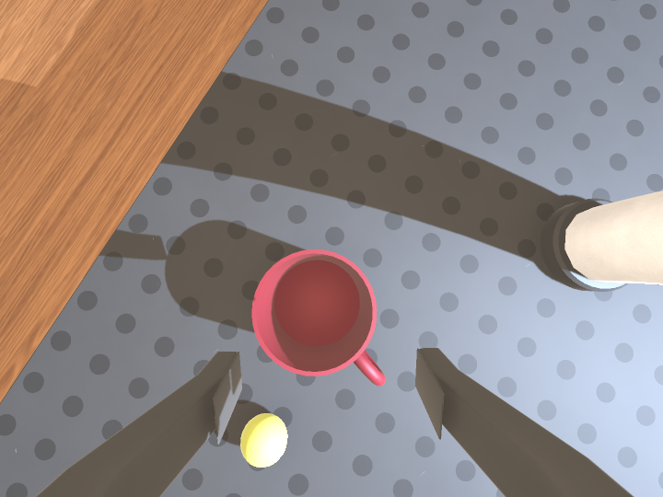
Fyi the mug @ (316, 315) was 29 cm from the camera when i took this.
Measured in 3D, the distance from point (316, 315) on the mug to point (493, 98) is 29 cm.
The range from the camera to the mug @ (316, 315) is 29 cm.
